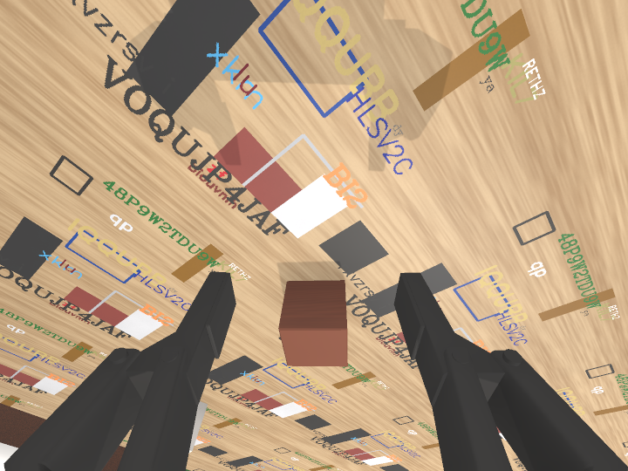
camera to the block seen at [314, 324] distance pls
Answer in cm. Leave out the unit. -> 18.9
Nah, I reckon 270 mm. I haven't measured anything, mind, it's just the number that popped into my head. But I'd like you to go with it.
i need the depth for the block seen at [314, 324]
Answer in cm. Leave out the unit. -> 18.9
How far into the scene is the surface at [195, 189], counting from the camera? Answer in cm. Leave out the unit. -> 18
